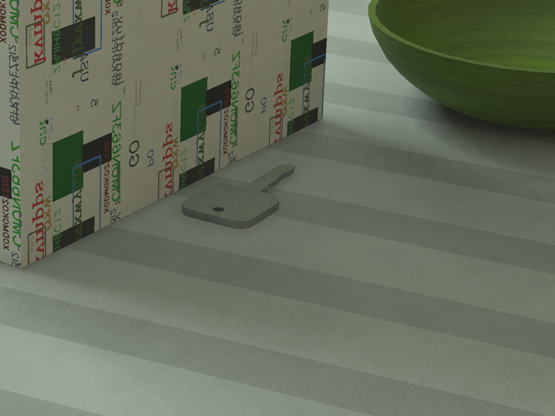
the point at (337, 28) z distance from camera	0.88 metres.
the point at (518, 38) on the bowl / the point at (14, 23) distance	0.301 metres.
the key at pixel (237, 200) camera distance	0.682 metres.
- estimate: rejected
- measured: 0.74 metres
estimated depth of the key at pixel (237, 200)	0.74 metres.
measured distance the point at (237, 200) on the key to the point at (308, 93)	0.095 metres.
